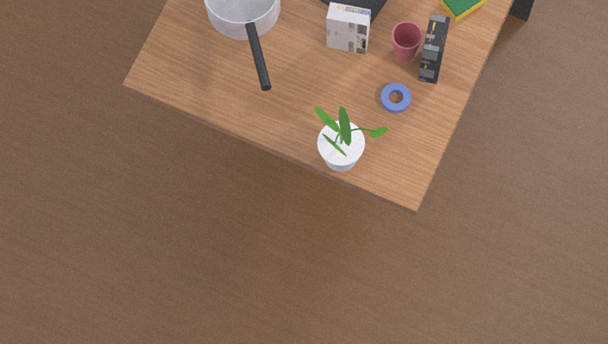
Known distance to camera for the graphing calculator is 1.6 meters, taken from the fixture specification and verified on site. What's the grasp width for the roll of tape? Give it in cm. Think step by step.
Depth ≈ 287.3 cm
Edges: (381, 98), (410, 98)
Size in the image = 410 - 381 = 29 px
Focal length ≈ 1320 px
Real size = depth × size in the image / focal length = 287.3 × 29 / 1320 = 6.3 cm
